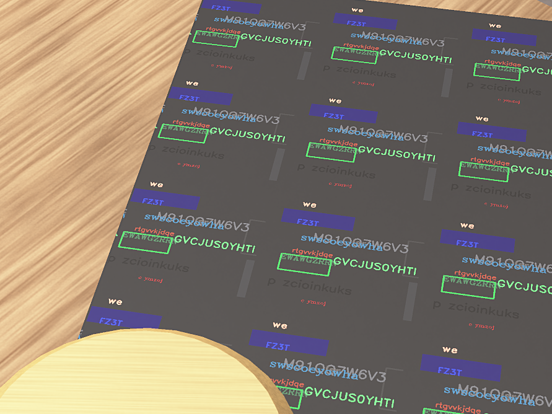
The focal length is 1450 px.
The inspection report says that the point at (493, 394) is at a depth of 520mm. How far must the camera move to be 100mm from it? It works out to 420mm.
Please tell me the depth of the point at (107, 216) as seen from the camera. Measured from the camera, the point at (107, 216) is 602mm away.
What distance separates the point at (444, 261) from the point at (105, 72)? Measured in 3D, the distance from the point at (444, 261) to the point at (105, 72) is 195mm.
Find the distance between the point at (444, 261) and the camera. The distance between the lens and the point at (444, 261) is 564mm.
